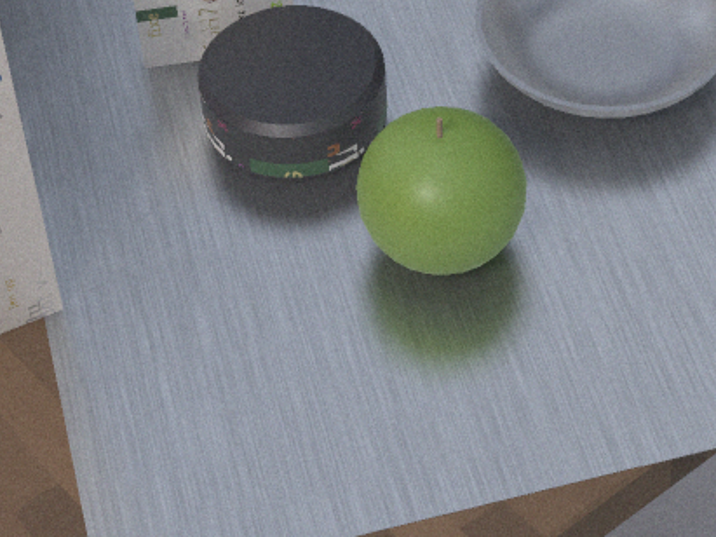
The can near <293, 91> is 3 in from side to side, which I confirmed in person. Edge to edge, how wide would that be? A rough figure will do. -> 3 in
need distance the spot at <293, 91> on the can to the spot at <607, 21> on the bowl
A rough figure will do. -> 6 in
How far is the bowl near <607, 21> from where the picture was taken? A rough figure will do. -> 40 in
